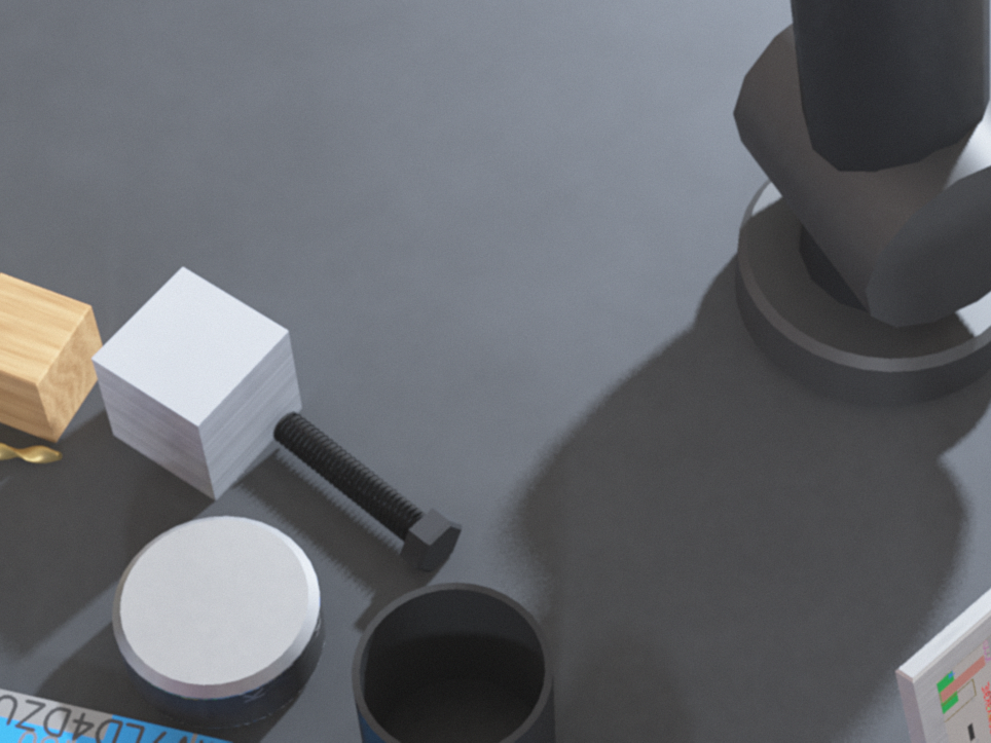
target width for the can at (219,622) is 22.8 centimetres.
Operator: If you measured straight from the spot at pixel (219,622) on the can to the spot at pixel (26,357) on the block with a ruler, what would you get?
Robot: ~15.5 centimetres
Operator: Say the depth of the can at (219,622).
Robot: ~101.9 centimetres
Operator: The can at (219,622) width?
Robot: ~8.3 centimetres
